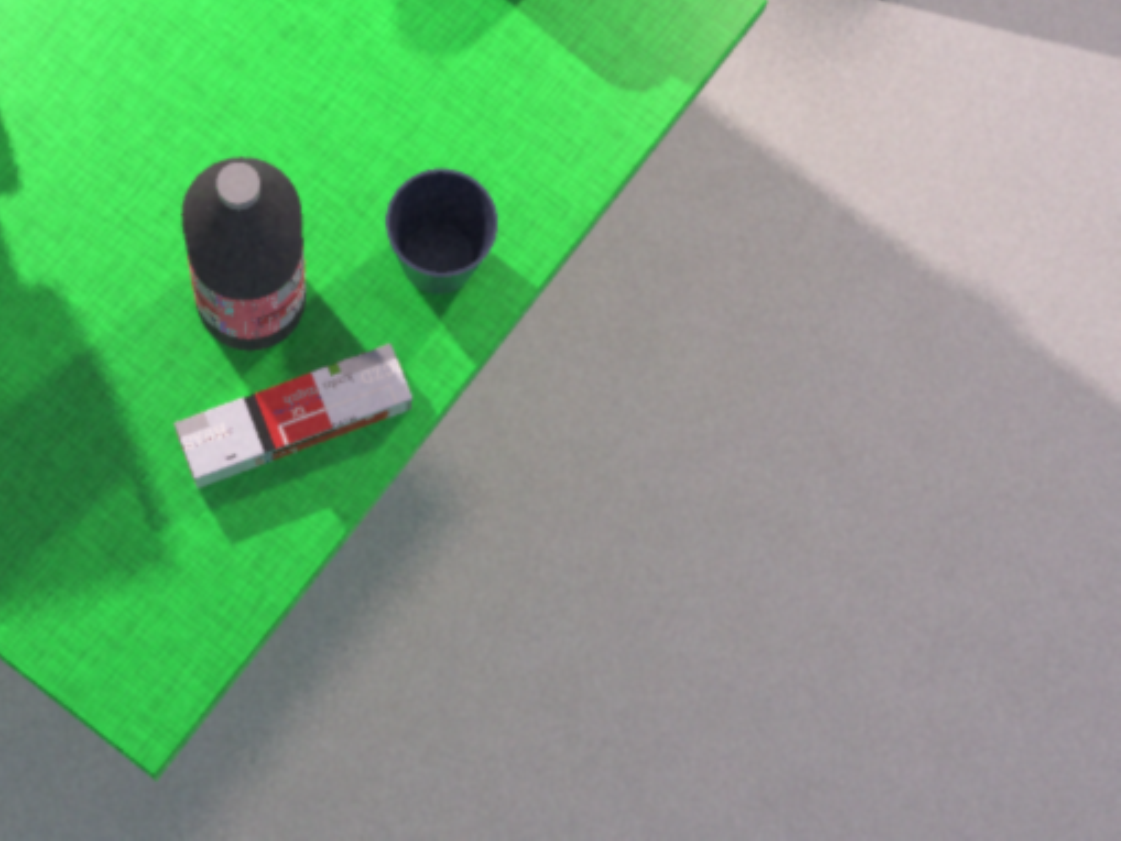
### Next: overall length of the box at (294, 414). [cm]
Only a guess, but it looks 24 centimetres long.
~18 centimetres

